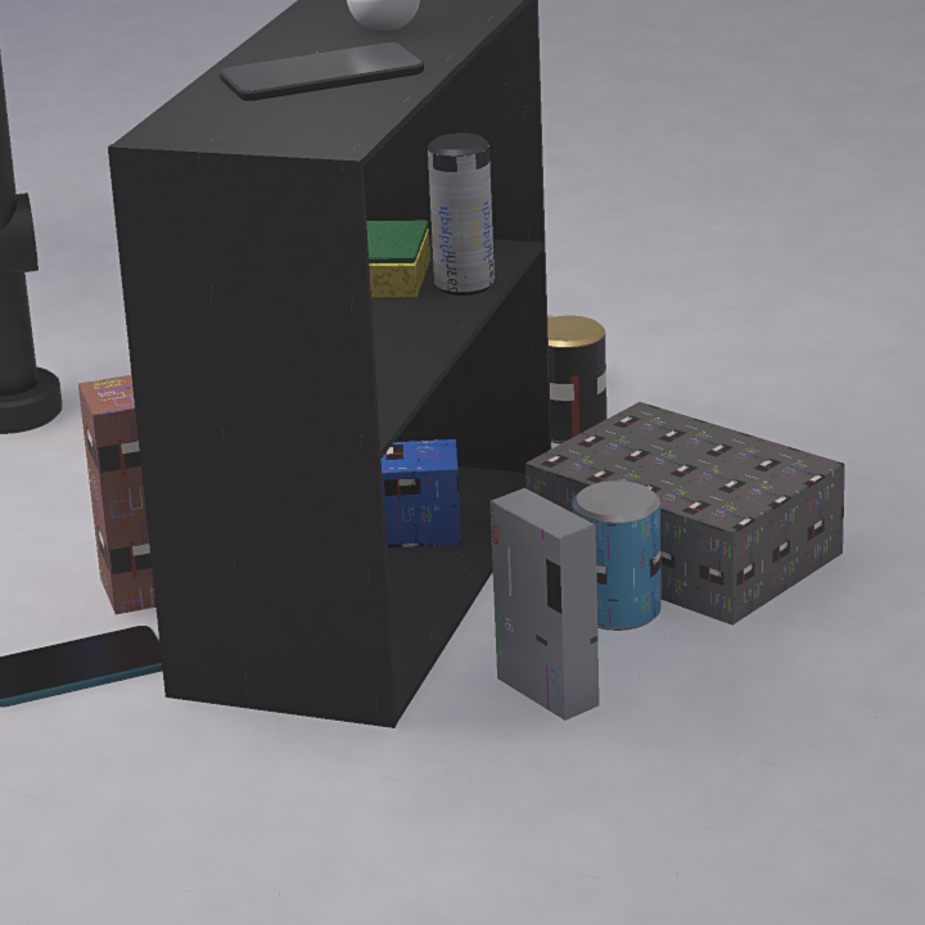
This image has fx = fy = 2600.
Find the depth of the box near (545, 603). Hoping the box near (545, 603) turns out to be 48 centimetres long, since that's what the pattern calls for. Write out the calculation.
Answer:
Real size ~ 17.6 cm
Edges: (541, 498), (550, 711)
Apparent size = sqrt((550 - 541)**2 + (711 - 498)**2) = 213 px
Depth = focal length * real size / apparent size = 2600 * 17.6 / 213 = 214.8 cm
